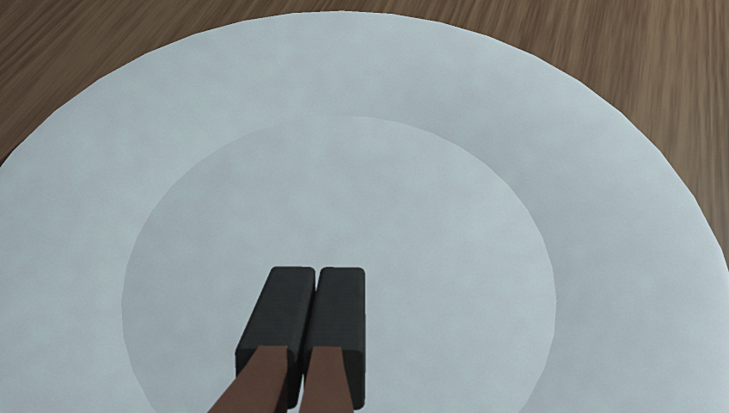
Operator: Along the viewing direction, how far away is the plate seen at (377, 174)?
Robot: About 23 cm.
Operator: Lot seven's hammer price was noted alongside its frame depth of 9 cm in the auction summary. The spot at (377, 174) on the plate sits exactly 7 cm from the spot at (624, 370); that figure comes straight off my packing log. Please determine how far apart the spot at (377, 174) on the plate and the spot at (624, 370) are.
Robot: 7 cm.
